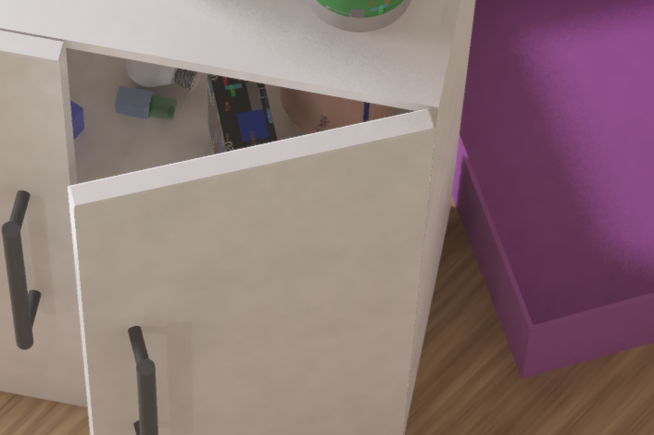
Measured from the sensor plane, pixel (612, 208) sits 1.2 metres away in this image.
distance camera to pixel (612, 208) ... 1.2 metres.
